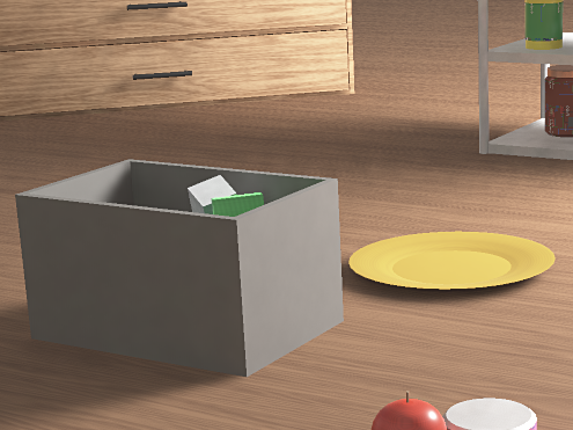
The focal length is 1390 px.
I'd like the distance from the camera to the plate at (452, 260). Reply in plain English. 1.8 meters from the camera.
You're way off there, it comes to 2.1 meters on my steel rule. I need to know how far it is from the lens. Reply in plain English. Using the given value, 2.1 meters.
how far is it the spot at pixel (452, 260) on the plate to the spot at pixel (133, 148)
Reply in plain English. I get 1.2 meters.
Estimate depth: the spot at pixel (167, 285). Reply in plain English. The depth is 1.7 meters.
